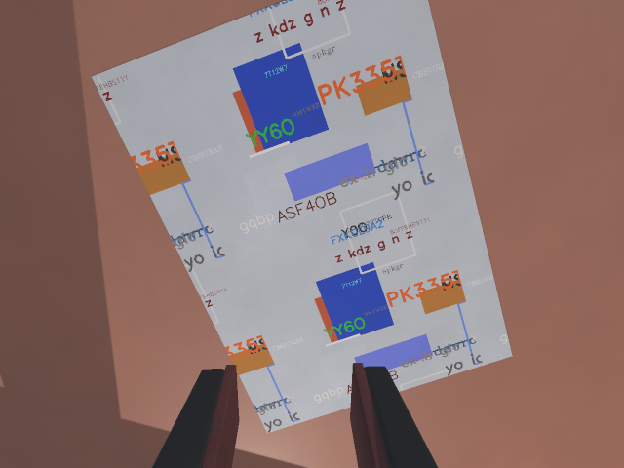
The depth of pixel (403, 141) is 0.282 meters.
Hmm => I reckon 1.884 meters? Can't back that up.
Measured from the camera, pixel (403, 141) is 0.282 meters away.
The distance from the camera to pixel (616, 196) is 0.3 meters.
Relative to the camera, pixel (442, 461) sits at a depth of 0.371 meters.
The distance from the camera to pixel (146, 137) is 0.275 meters.
